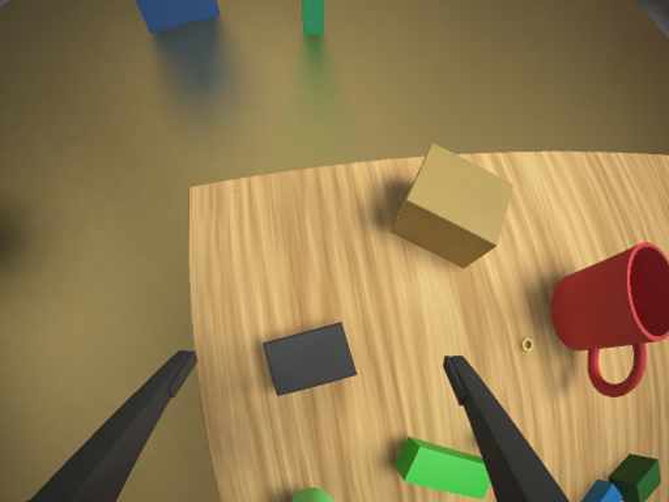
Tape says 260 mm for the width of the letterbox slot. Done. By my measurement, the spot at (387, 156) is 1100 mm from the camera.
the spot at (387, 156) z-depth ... 1100 mm
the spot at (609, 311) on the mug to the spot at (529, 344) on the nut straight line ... 61 mm
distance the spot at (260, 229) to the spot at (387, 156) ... 964 mm
